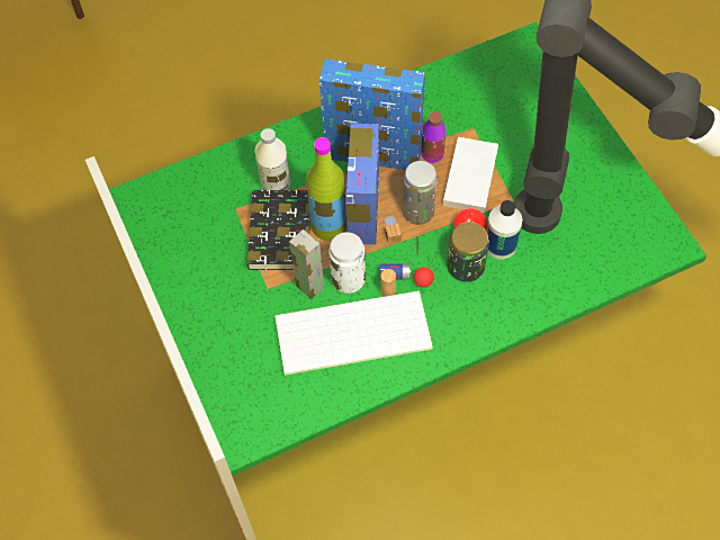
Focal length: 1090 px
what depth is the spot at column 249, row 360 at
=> 2.2 m.
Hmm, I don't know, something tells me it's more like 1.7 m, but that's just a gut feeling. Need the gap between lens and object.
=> 2.2 m.
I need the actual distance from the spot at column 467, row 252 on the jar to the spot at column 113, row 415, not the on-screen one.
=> 1.41 m.
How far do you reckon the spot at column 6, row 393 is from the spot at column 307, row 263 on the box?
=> 1.45 m.
